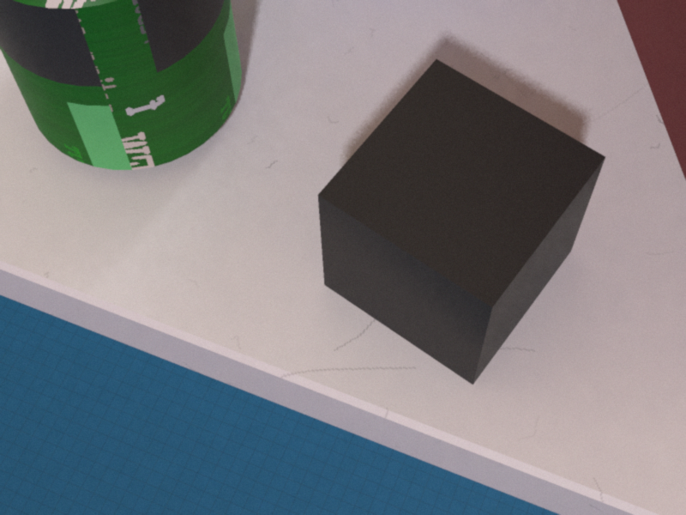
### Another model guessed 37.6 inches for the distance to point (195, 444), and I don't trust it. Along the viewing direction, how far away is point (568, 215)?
11.6 inches

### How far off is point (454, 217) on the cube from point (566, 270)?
2.7 inches

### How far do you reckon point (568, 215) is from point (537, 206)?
0.5 inches

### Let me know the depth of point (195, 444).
51.1 inches

